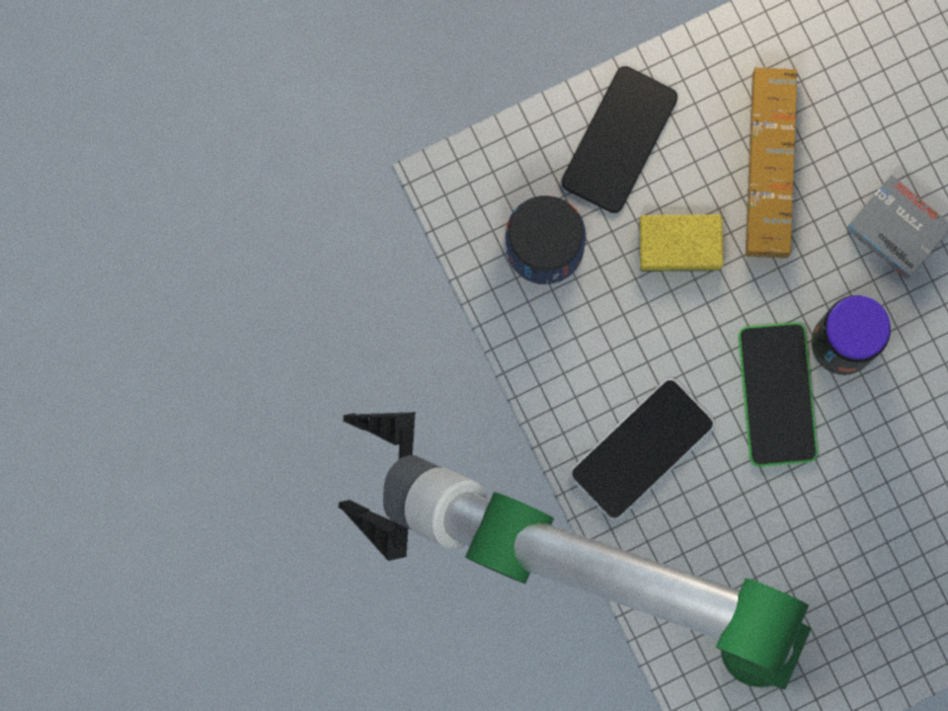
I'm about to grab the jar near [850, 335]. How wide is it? 0.07 m
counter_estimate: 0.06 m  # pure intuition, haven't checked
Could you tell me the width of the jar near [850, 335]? 0.07 m
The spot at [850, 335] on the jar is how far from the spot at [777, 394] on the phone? 0.16 m
